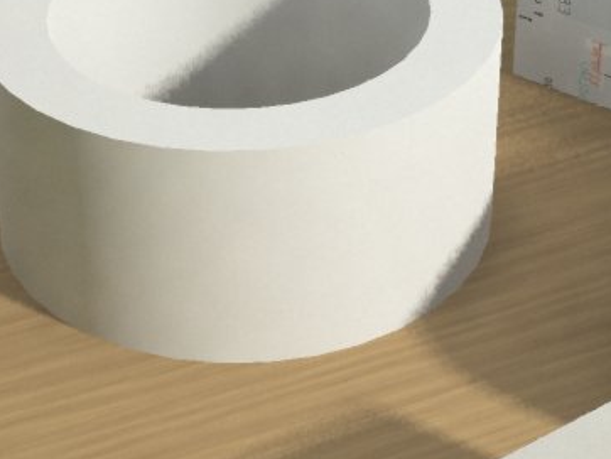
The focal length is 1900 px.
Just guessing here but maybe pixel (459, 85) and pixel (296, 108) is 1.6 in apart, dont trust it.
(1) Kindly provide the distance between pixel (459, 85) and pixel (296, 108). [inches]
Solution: The segment joining pixel (459, 85) and pixel (296, 108) has a length of 1.2 in.
